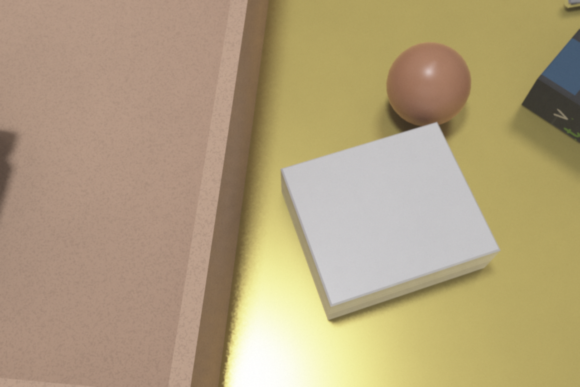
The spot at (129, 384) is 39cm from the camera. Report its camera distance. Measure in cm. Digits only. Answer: 39
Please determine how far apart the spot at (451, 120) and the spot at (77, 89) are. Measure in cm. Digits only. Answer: 29
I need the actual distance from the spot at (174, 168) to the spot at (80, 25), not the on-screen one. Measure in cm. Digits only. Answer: 15
